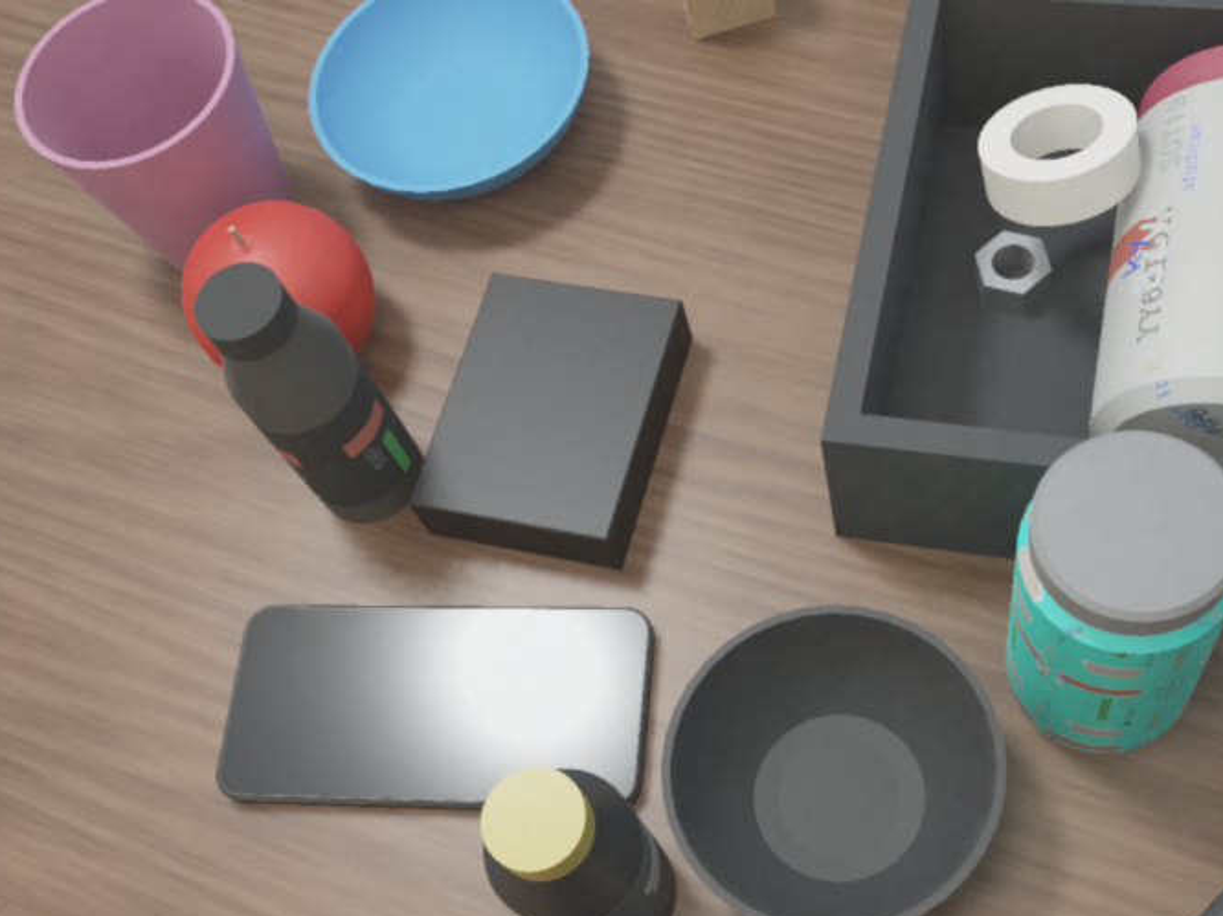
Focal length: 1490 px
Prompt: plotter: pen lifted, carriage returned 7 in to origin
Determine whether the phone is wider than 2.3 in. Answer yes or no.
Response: yes

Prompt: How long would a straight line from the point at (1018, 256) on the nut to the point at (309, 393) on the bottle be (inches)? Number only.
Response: 10.7

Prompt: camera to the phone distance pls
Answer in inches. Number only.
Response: 21.3

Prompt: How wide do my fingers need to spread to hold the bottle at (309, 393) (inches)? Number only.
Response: 1.6

